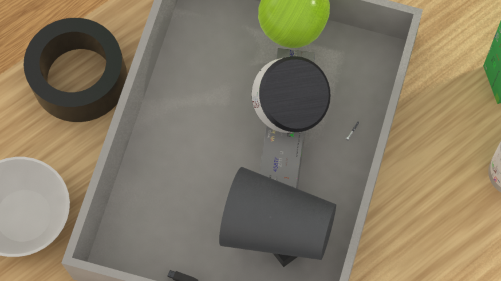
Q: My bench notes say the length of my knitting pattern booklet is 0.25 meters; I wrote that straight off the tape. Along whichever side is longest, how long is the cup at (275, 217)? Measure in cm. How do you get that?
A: Depth ≈ 125.5 cm
Edges: (225, 204), (330, 231)
Apparent size = sqrt((330 - 225)^2 + (231 - 204)^2) = 108 px
Focal length ≈ 1190 px
True size = depth * apparent size / focal length = 125.5 * 108 / 1190 = 11.4 cm
